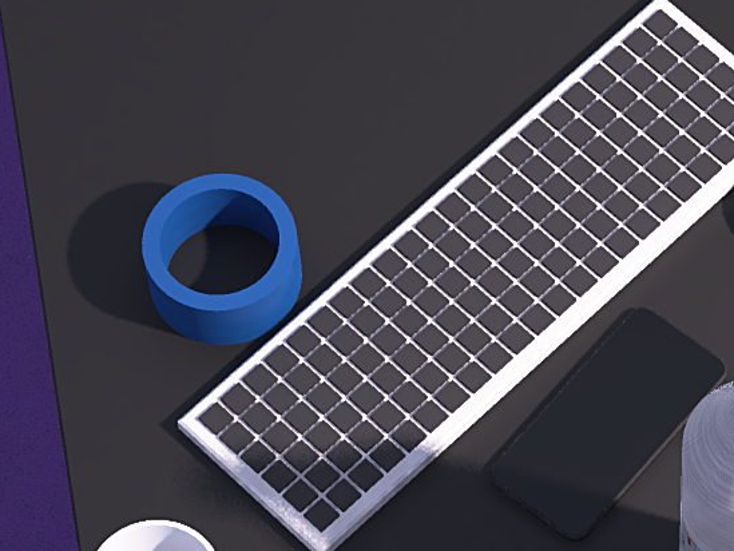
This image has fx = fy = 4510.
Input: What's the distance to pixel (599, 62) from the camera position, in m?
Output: 2.93 m.
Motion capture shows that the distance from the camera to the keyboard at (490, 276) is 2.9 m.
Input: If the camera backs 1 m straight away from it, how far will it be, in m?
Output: 3.9 m.
